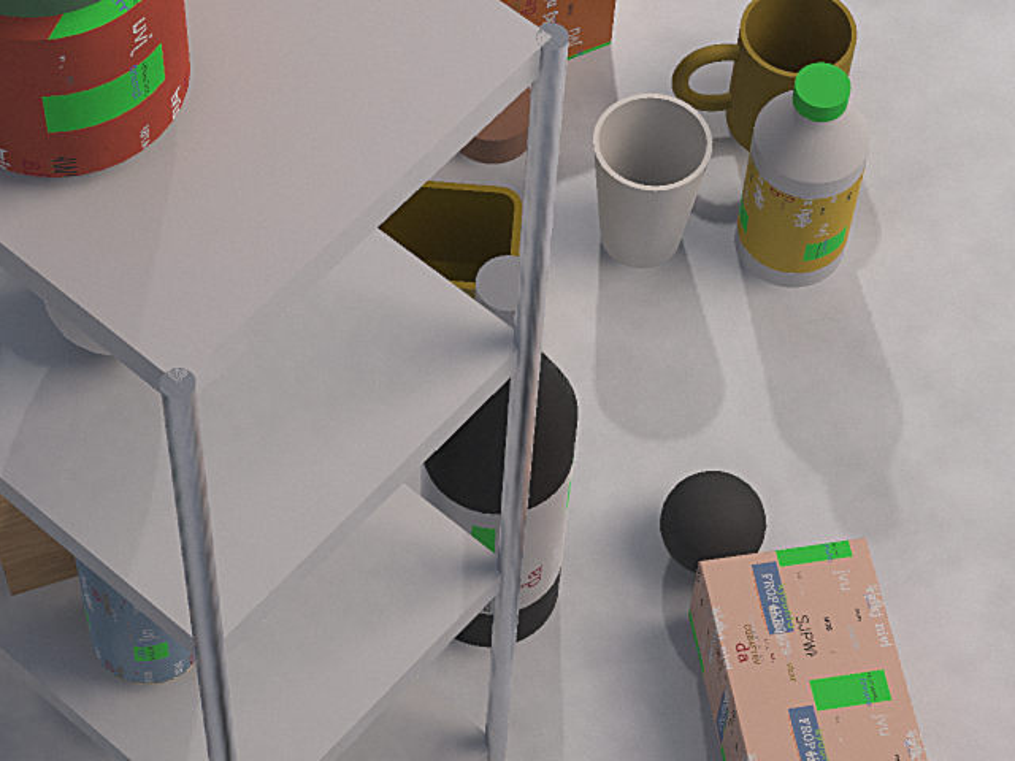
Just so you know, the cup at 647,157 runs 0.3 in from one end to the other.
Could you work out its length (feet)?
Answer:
About 0.3 feet, going by the photo. Is 0.3 in a typo?
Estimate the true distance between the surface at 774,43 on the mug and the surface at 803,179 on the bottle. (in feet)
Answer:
About 0.5 feet
